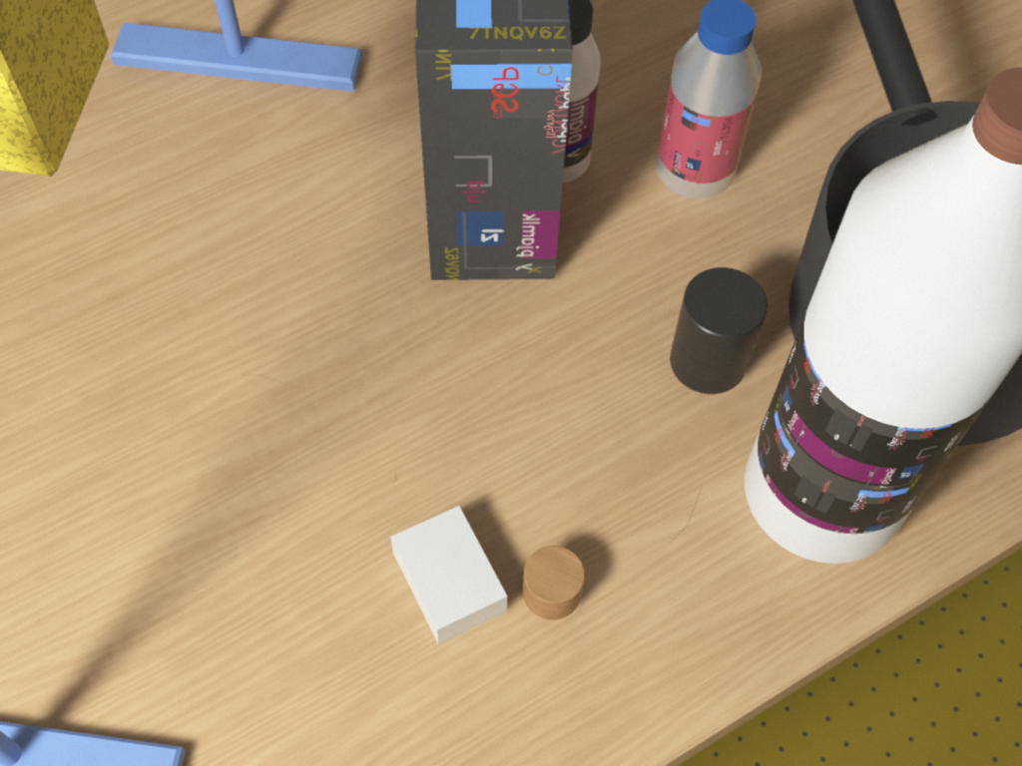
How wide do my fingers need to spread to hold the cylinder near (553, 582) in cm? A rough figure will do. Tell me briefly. Close to 3 cm.
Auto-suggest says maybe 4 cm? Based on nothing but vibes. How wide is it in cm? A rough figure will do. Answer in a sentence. That'd be about 3 cm.
